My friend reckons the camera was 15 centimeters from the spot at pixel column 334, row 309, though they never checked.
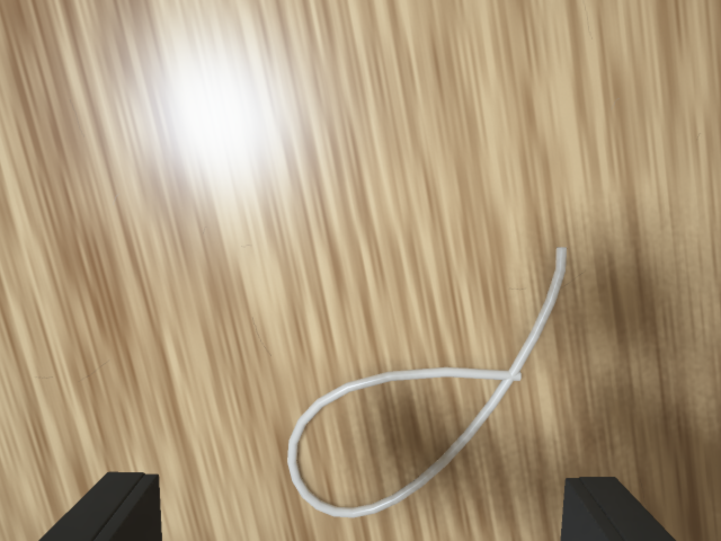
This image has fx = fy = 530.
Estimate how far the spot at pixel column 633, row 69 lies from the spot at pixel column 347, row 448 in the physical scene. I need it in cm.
around 20.2 centimeters
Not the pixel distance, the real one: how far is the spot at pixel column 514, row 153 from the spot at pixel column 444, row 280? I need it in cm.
around 6 centimeters
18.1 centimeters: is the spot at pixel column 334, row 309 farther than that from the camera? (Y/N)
Y
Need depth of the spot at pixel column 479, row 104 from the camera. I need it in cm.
around 21.8 centimeters
